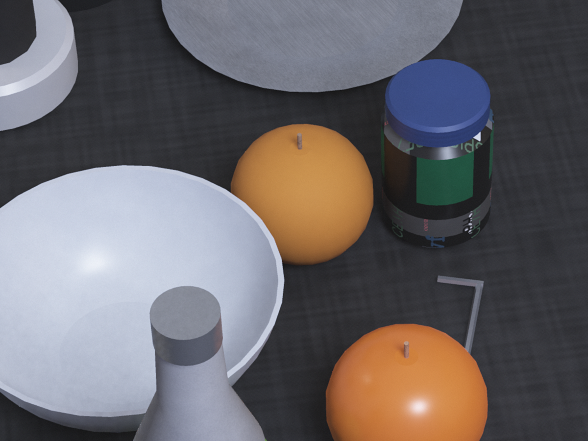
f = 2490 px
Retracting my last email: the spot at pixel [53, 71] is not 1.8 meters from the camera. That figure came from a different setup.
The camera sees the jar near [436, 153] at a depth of 1.32 meters.
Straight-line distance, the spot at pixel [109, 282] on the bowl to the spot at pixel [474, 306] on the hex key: 0.2 meters.
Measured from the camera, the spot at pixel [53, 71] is 1.44 meters away.
